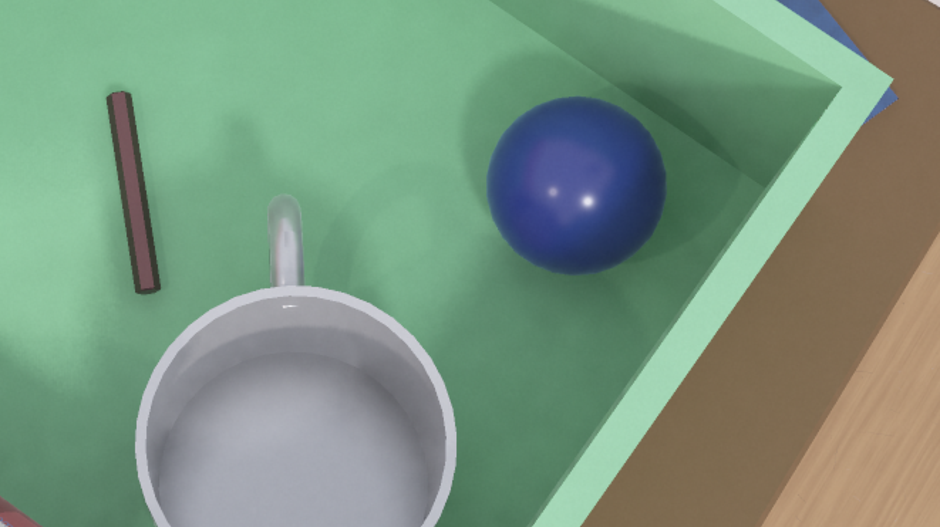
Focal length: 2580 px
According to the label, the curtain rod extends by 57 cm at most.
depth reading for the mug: 82.3 cm
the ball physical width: 5.5 cm
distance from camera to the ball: 78.9 cm
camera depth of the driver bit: 83.8 cm
